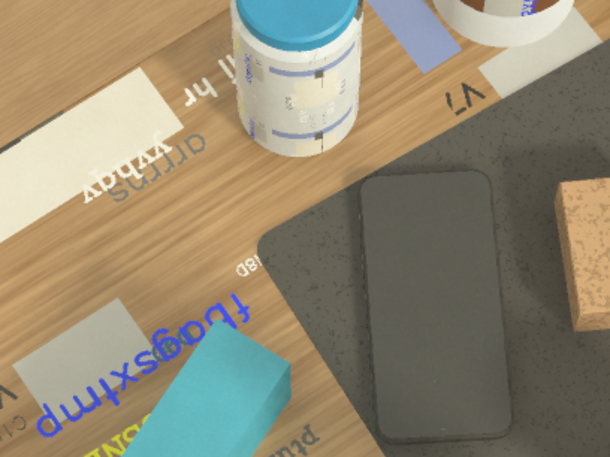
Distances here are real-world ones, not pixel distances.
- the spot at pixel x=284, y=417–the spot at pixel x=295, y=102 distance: 0.17 m
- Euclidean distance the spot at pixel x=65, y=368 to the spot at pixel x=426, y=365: 0.2 m
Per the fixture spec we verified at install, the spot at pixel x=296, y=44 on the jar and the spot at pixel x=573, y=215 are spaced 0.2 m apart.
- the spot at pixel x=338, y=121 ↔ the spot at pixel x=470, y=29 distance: 0.11 m
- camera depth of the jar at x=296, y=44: 1.21 m
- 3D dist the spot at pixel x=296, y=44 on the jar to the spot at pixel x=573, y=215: 0.2 m
